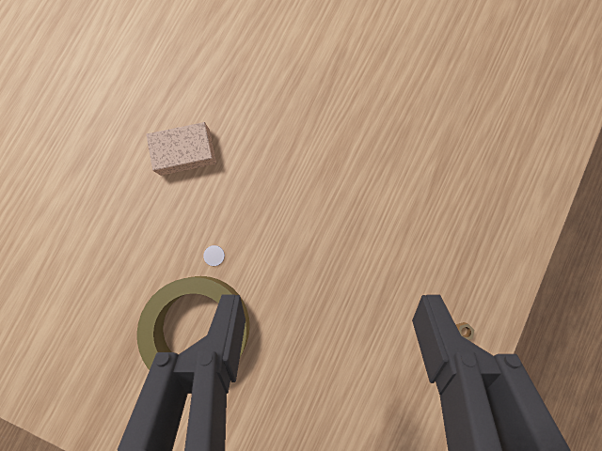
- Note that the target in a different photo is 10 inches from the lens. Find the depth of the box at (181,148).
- roughly 13 inches
